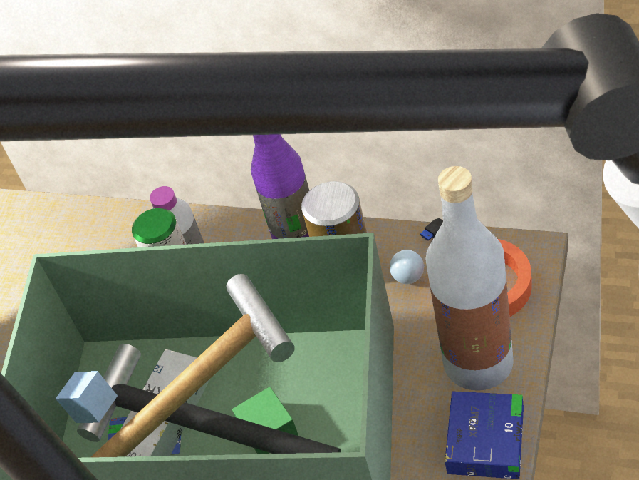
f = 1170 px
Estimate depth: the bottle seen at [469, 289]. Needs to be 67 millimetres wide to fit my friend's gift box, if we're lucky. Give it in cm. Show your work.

True span ≈ 7.3 cm
Edges: (429, 282), (505, 274)
Span in pixels = √((505 − 429)² + (282 − 274)²) = 76 px
Distance from the camera = focal length × true span / span in pixels = 1170 × 7.3 / 76 = 112.4 cm
